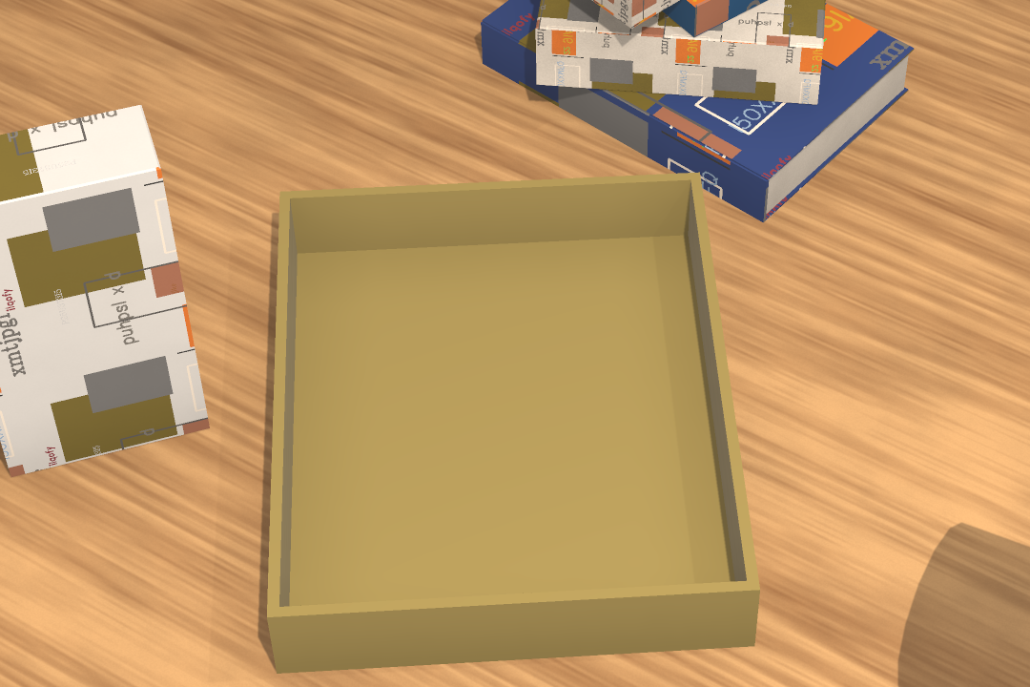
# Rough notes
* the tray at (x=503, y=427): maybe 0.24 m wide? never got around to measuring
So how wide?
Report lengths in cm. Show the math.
Distance: about 101.8 cm
Edge pixels: (273, 432), (732, 406)
Apparent size = sqrt((732 - 273)^2 + (432 - 406)^2) = 460 px
Focal length: about 2300 px
Real size = distance * apparent size / focal length = 101.8 * 460 / 2300 = 20.4 cm
